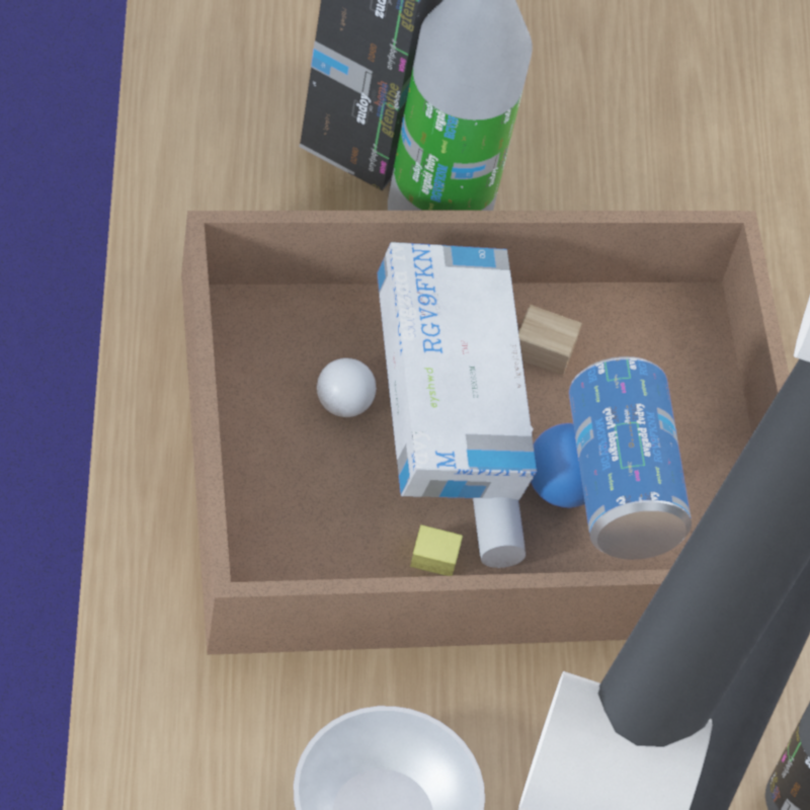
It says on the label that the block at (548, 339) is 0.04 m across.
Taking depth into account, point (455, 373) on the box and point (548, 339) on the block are 0.11 m apart.
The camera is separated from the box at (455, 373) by 1.88 m.
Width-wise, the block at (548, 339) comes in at 0.04 m.
